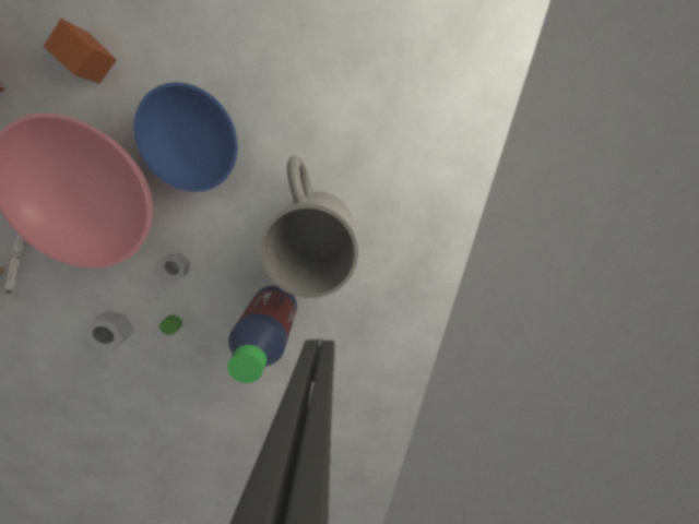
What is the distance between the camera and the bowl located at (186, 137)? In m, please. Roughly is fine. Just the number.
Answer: 0.28
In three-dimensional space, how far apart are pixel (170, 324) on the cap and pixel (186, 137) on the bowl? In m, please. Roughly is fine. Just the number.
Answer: 0.22
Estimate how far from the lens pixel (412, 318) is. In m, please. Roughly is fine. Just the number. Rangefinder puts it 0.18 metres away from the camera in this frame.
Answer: 0.18
